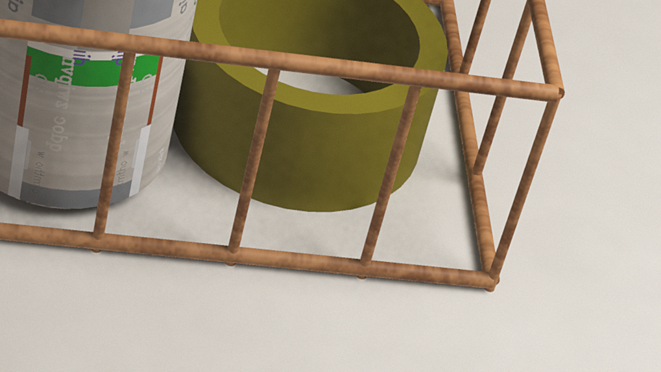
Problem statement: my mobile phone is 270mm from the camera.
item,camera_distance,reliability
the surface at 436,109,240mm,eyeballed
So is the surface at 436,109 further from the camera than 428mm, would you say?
yes
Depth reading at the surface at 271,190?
about 786mm
